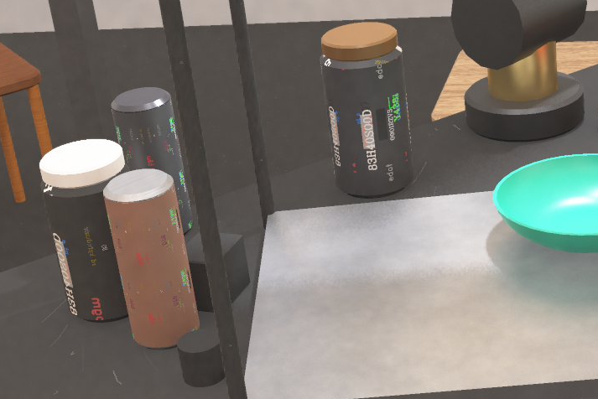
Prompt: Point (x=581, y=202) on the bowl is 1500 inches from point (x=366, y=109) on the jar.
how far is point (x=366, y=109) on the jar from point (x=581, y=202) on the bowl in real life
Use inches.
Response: It looks closer to 8.1 inches, so I'd double-check that 1500 inches.

